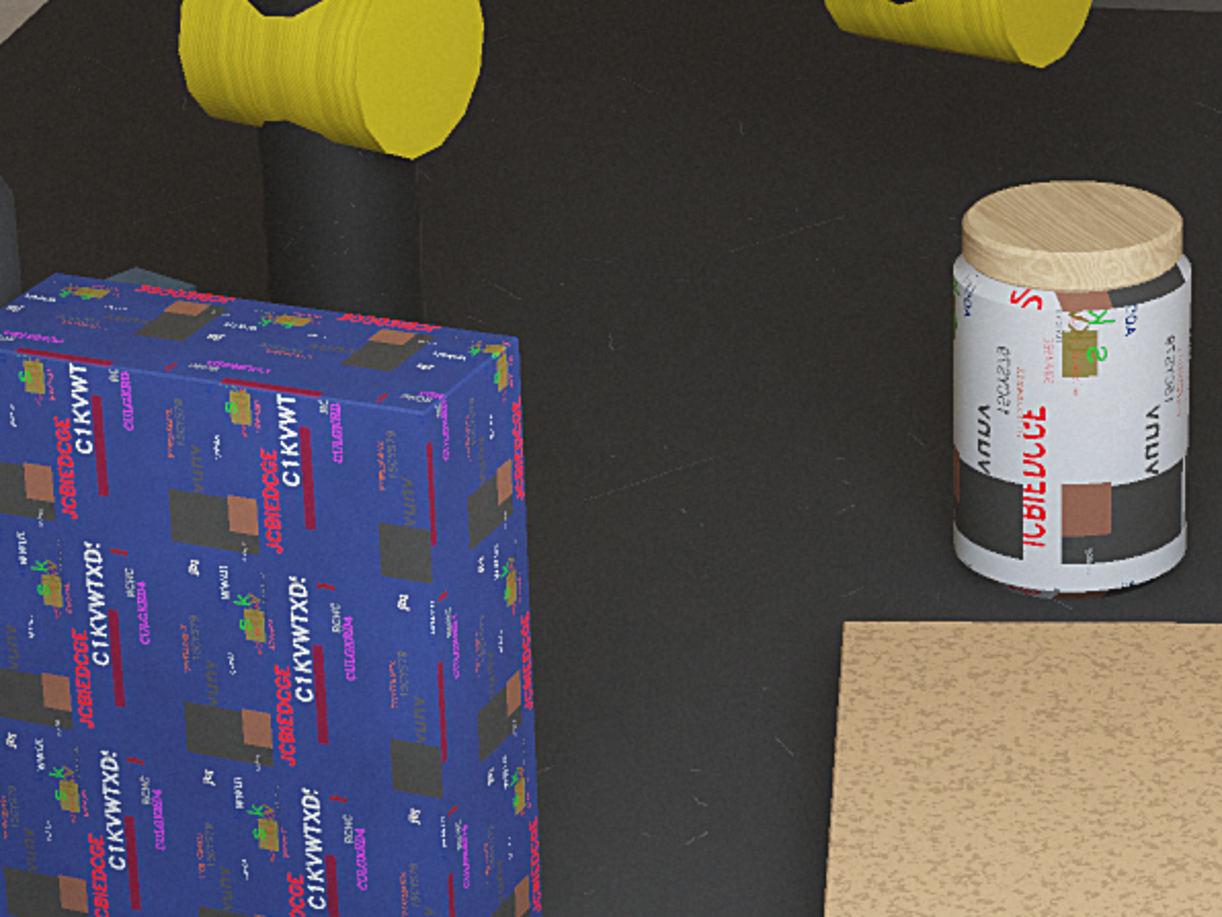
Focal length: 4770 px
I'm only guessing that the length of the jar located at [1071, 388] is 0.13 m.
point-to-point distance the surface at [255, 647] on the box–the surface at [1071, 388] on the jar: 0.39 m
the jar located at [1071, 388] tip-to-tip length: 0.15 m
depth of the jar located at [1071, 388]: 1.69 m
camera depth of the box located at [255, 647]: 1.43 m
